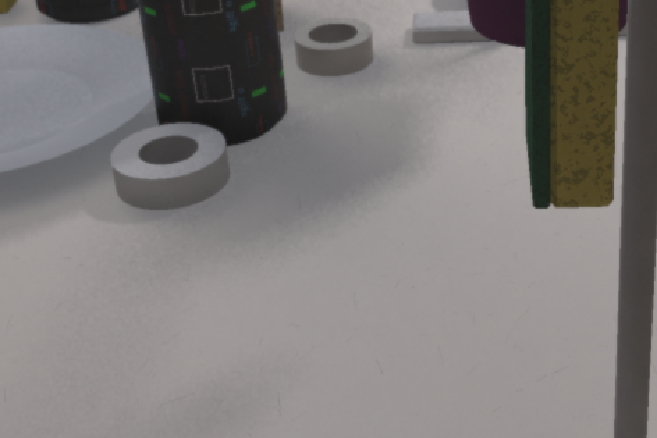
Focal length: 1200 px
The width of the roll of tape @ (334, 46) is 50 millimeters.
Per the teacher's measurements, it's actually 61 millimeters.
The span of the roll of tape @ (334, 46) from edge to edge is 61 millimeters.
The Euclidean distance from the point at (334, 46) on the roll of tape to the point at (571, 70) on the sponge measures 486 millimeters.
